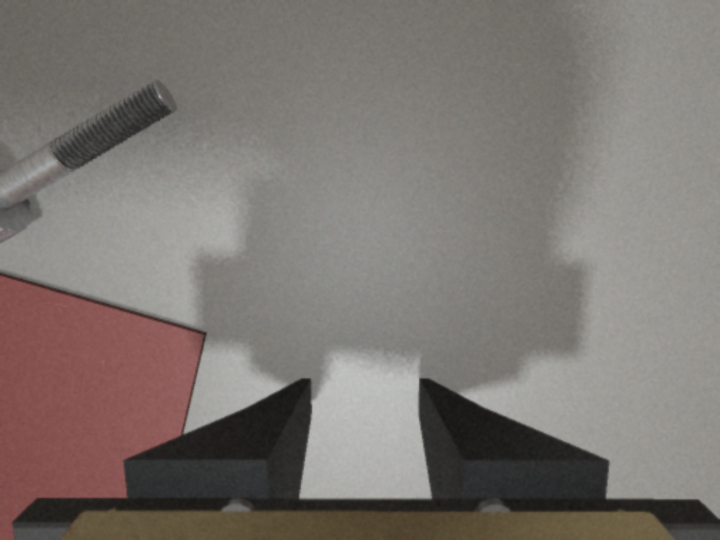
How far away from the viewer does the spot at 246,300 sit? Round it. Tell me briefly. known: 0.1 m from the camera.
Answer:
The camera is 0.1 m from the spot at 246,300.
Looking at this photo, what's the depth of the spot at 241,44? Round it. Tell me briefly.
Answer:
0.09 m from the camera.
